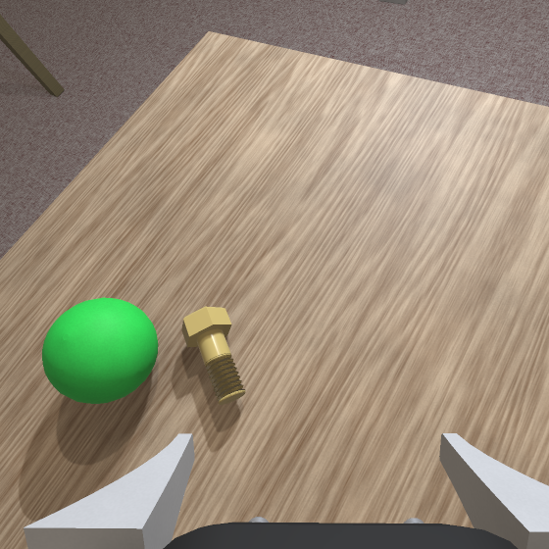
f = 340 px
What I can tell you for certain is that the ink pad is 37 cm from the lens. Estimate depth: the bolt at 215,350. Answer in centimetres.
18.5cm from the camera.
